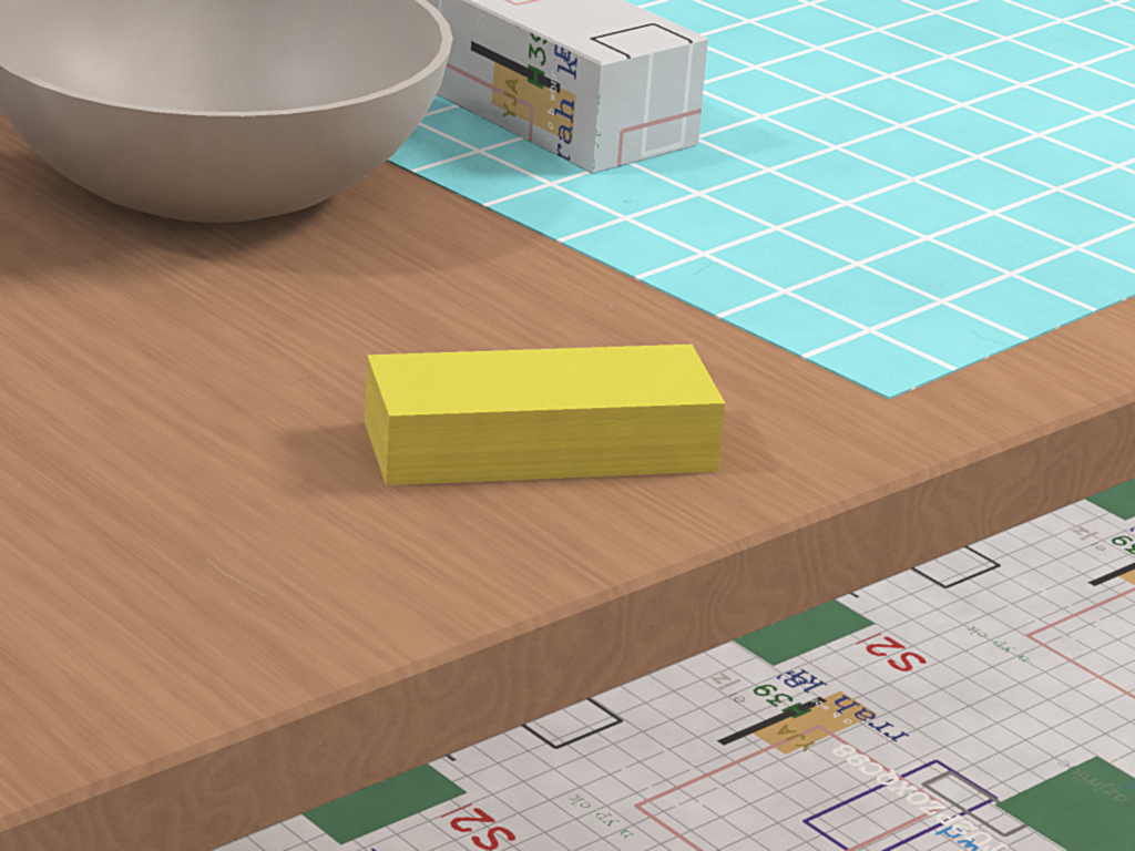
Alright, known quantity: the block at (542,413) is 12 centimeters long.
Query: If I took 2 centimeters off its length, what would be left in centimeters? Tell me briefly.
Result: That comes to 10 centimeters.
